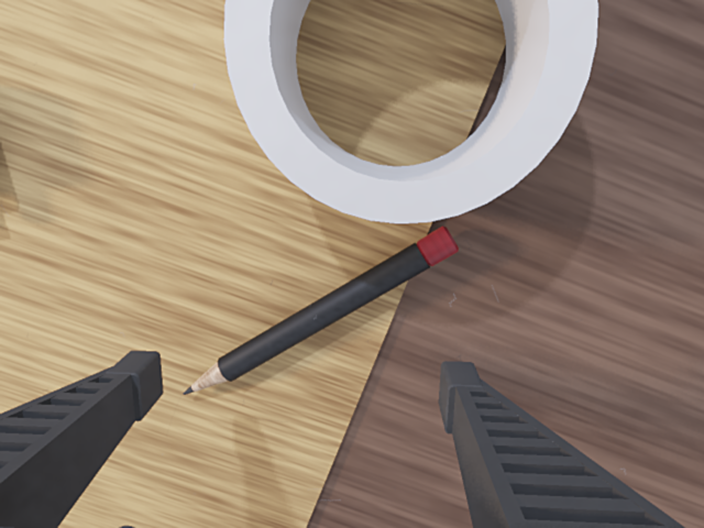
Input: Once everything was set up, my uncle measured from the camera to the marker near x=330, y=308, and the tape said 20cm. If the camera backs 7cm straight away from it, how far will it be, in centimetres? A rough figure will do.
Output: 27cm
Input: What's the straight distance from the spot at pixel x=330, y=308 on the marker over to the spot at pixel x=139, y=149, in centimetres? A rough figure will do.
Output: 10cm
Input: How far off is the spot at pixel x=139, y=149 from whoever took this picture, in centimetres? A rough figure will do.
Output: 20cm
